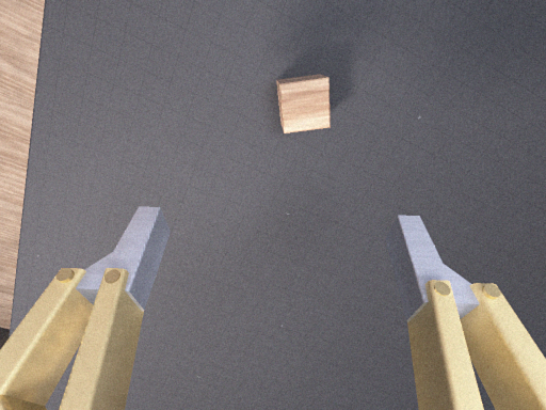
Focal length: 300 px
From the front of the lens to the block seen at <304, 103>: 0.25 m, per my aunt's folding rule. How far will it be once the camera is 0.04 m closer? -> 0.21 m
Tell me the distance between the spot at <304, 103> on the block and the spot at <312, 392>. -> ~0.482 m
